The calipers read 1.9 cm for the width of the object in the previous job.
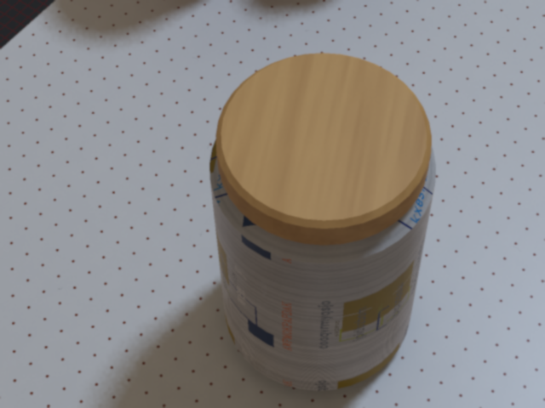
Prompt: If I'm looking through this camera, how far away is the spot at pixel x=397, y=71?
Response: ~59.9 cm

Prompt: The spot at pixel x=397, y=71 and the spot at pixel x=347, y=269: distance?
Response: ~21.1 cm

